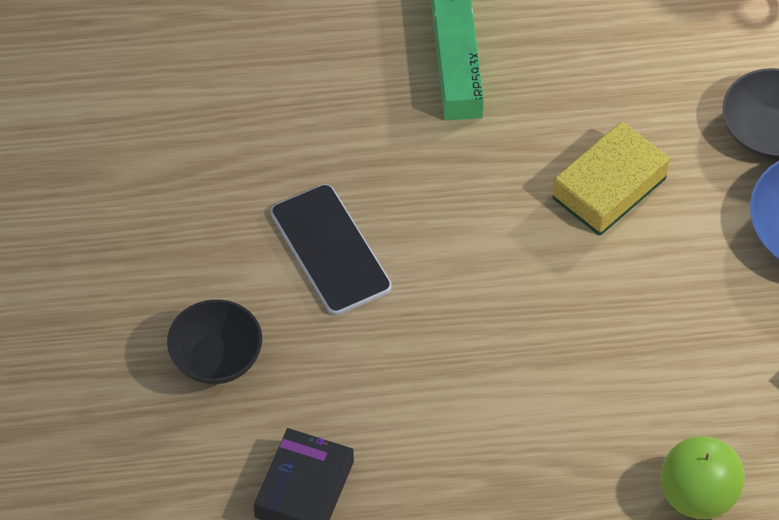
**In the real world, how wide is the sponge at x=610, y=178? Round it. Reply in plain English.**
The sponge at x=610, y=178: about 8 centimeters.

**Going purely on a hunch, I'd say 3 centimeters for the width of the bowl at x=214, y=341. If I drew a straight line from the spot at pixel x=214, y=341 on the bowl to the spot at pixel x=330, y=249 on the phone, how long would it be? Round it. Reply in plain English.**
roughly 16 centimeters

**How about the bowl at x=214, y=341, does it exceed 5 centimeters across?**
Yes

